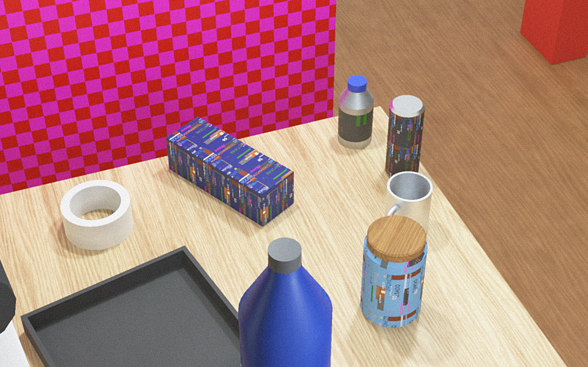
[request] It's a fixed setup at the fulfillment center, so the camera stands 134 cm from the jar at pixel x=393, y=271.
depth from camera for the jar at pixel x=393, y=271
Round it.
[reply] 134 cm
